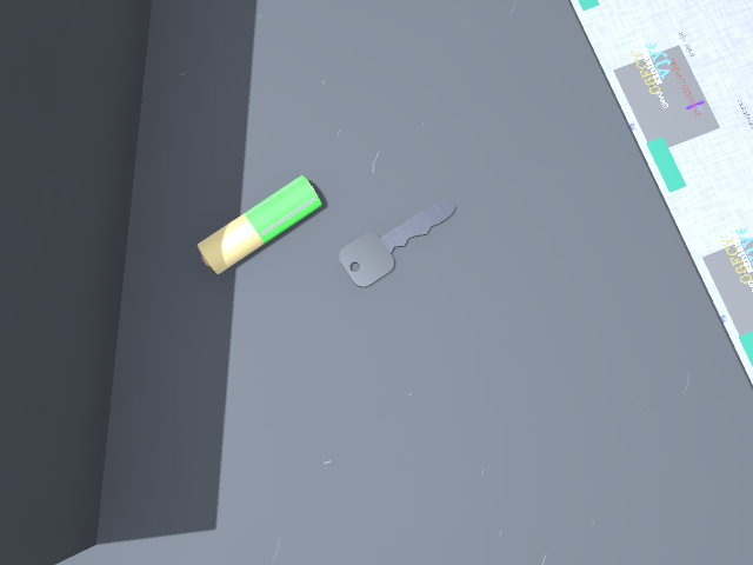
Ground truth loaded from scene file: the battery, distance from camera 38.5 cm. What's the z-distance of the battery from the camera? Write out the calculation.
Depth = 38.5 cm (given)
Answer: 38.5 cm
